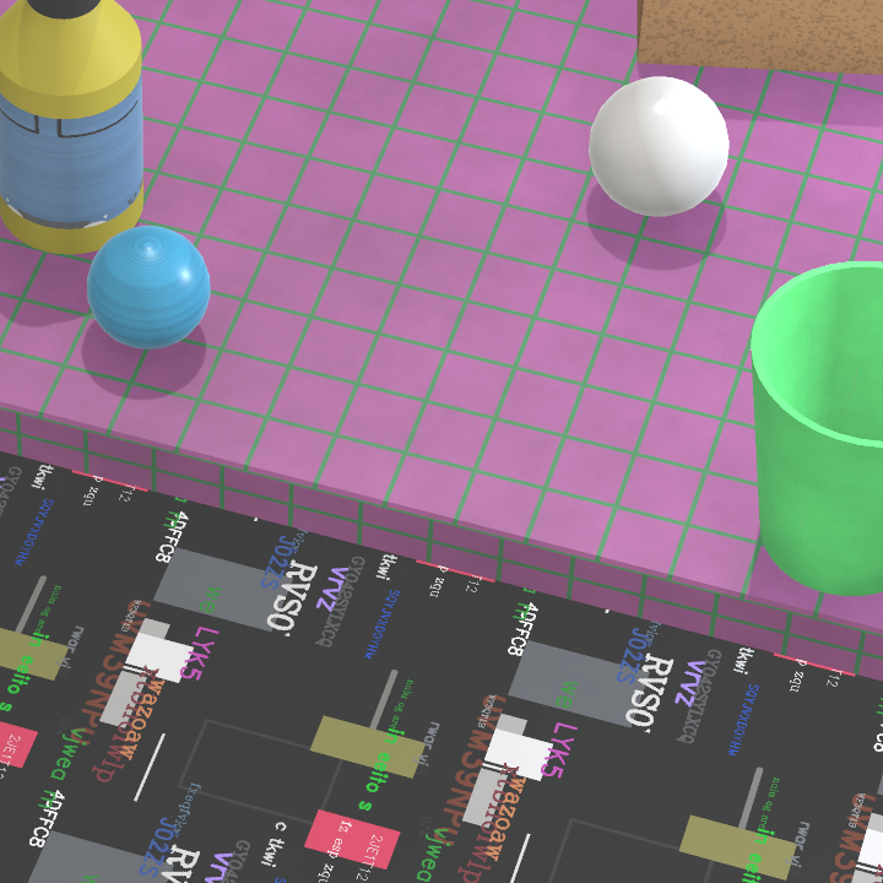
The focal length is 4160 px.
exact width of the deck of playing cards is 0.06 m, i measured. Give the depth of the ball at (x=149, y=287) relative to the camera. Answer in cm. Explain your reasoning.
Real size: about 4.8 cm
Opposite edges: (87, 287), (209, 287)
Size in the image = 209 - 87 = 122 px
Depth = focal length * real size / size in the image = 4160 * 4.8 / 122 = 163.7 cm
